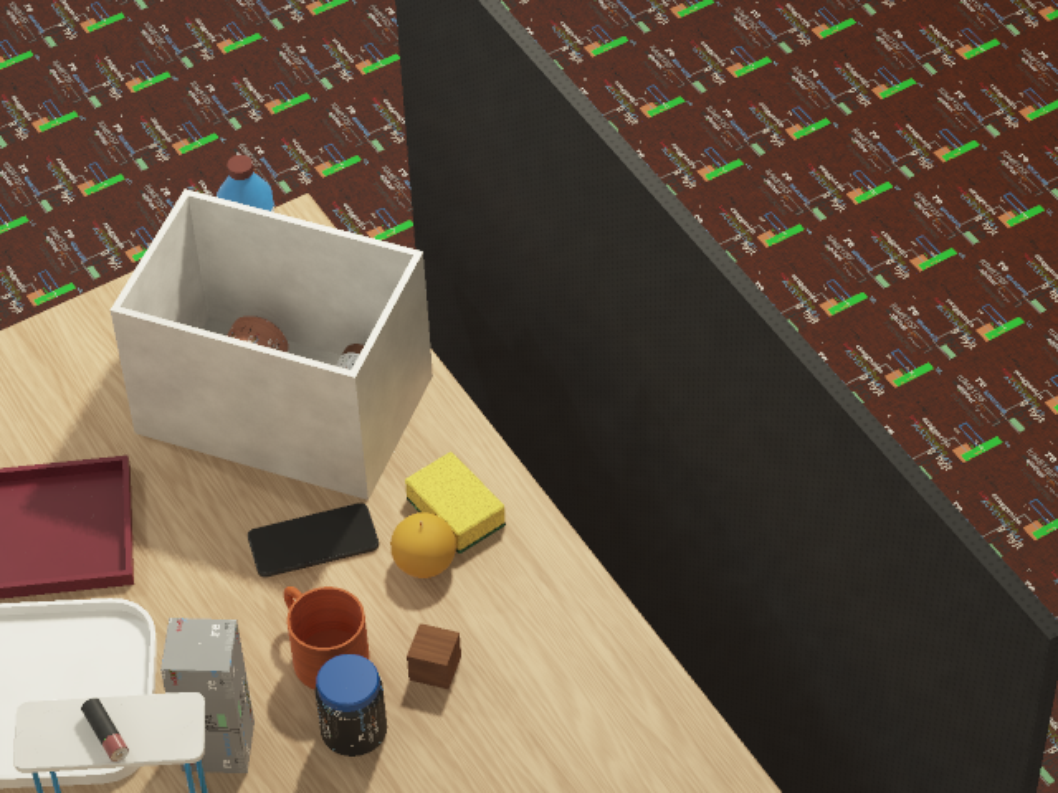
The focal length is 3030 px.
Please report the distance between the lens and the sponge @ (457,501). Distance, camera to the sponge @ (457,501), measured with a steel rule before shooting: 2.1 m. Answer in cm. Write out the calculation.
Distance = 210.0 cm (as stated)
No estimate is needed, so the answer is 210.0 cm.
